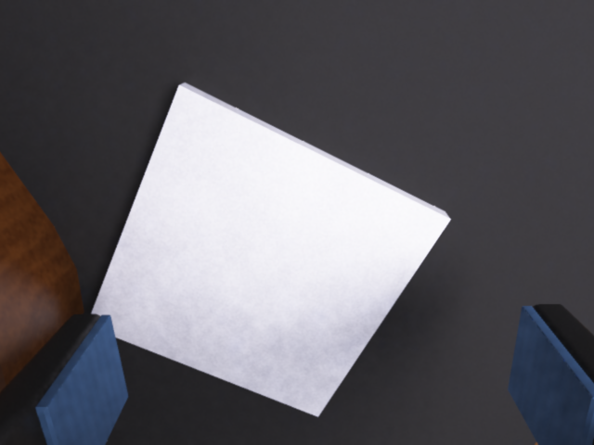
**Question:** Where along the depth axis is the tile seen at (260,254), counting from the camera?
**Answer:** It's roughly 12 centimeters from the lens.

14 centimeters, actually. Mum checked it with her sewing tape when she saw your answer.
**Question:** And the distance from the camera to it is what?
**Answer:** The answer is 14 centimeters.

